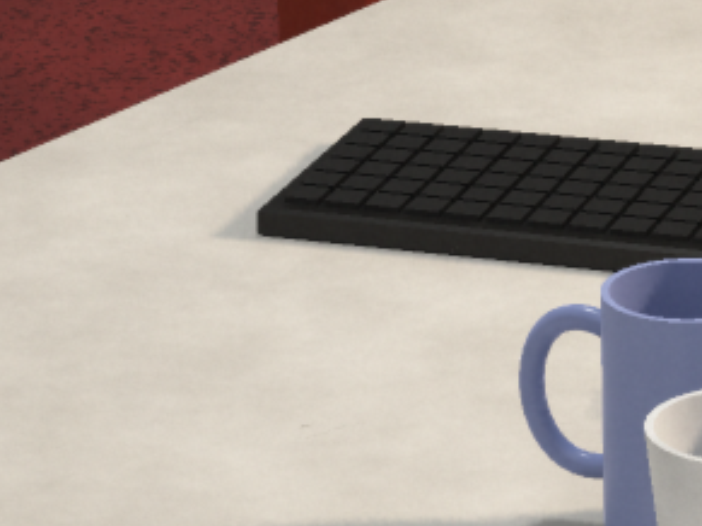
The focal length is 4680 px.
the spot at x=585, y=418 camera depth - 187 cm.
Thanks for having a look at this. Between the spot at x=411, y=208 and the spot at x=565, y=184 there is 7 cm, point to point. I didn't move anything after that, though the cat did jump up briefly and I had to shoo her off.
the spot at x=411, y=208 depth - 196 cm.
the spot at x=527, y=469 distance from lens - 174 cm.
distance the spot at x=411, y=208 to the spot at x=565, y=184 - 7 cm.
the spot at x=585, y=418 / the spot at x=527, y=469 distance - 5 cm.
